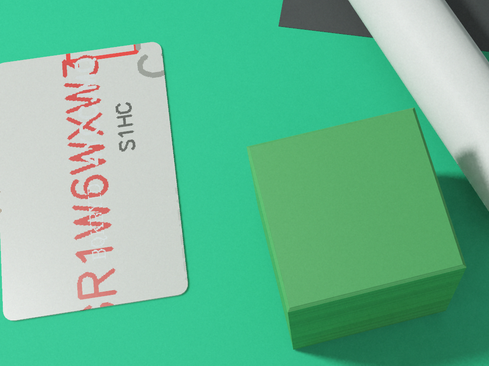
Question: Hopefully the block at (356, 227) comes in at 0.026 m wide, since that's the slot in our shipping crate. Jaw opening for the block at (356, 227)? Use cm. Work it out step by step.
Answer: Distance: about 24.0 cm
Opposite edges: (268, 248), (445, 204)
Apparent size = sqrt((445 - 268)^2 + (248 - 204)^2) = 182 px
Focal length: about 950 px
Actual size = distance * apparent size / focal length = 24.0 * 182 / 950 = 4.6 cm
